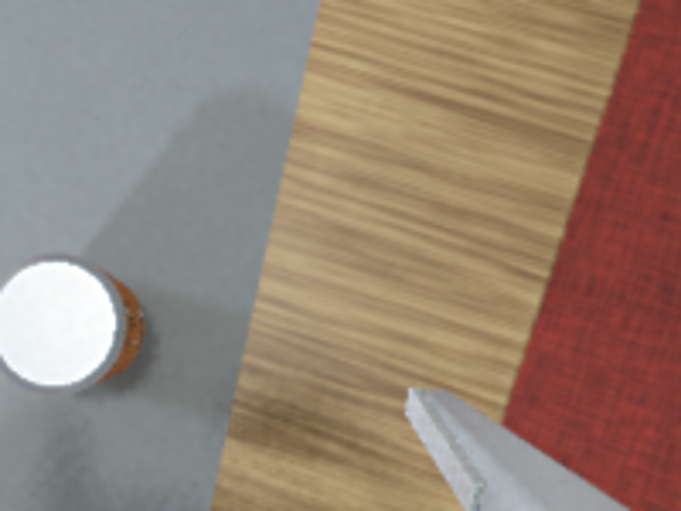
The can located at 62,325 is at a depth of 36.5 cm.
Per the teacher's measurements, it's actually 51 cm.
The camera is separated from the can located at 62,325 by 51 cm.
